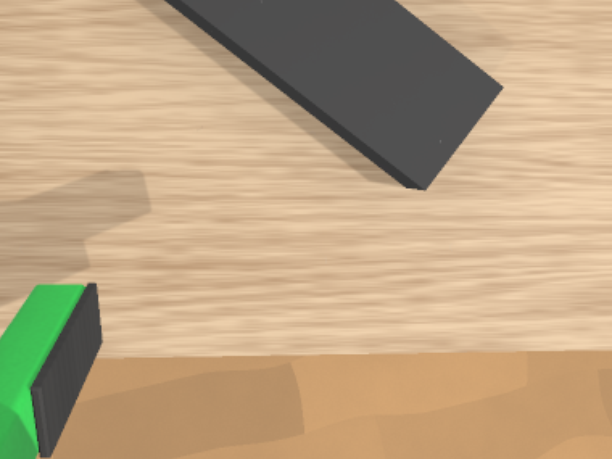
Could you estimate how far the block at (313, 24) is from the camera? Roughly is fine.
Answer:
30 cm
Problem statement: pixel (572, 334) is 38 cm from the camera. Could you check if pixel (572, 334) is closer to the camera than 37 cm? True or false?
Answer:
false
